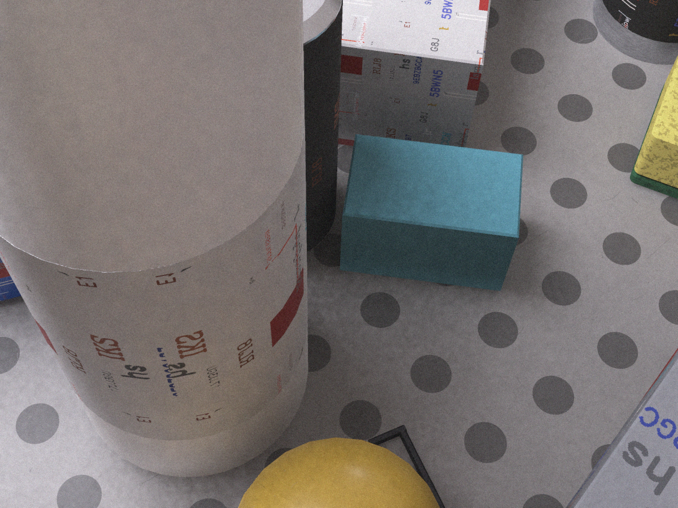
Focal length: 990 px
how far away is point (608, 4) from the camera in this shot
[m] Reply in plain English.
The camera sees point (608, 4) at a depth of 0.462 m.
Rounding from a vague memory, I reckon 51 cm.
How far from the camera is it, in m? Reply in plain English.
The z-distance from the camera to point (608, 4) is 0.462 m.
